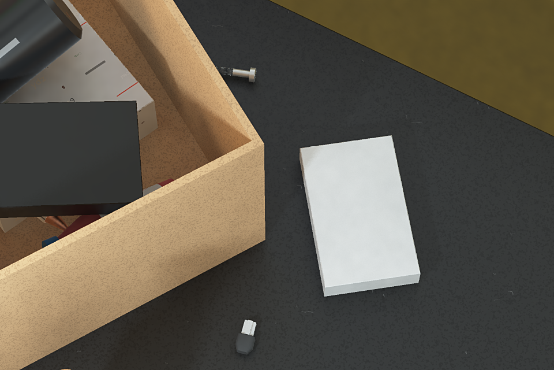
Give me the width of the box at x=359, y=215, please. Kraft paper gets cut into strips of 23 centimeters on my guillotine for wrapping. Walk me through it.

Distance from the camera: about 163.7 cm
Edges: (311, 224), (406, 206)
Size in the image = sqrt((406 - 311)^2 + (224 - 206)^2) = 97 px
Focal length: about 1630 px
Real size = distance from the camera * size in the image / focal length = 163.7 * 97 / 1630 = 9.7 cm
